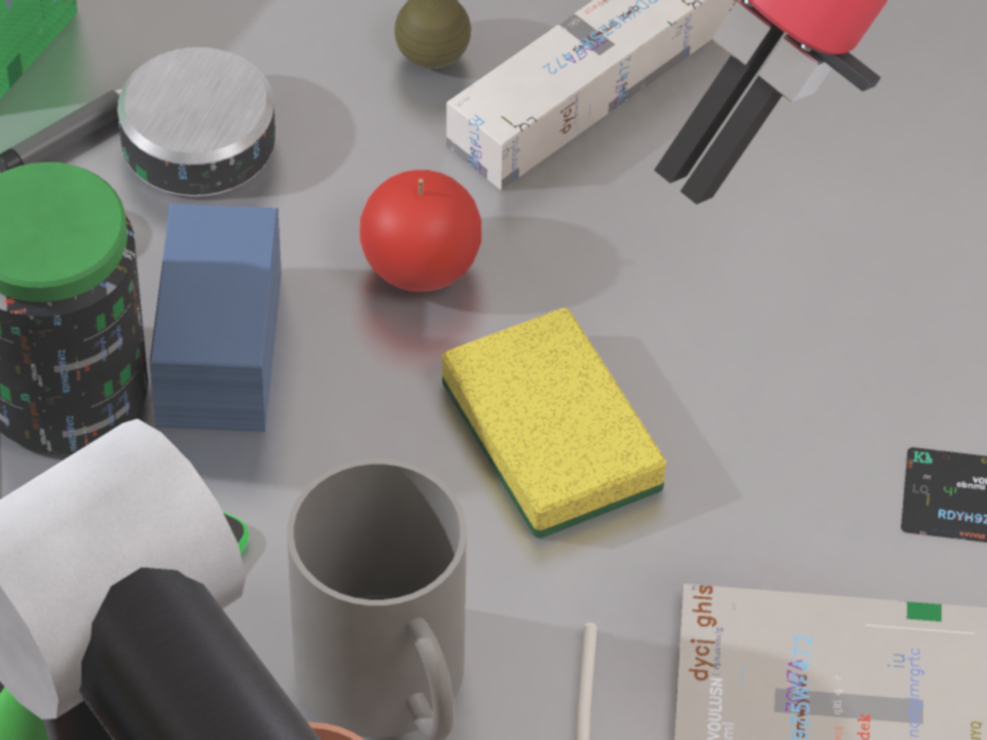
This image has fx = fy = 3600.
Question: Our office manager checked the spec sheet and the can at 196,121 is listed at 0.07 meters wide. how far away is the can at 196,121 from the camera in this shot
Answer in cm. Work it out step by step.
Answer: Physical size ≈ 7.0 cm, as given
Edges: (118, 121), (275, 121)
Size in the image = 275 - 118 = 157 px
Distance from the camera = focal length × physical size / size in the image = 3600 × 7.0 / 157 = 160.5 cm
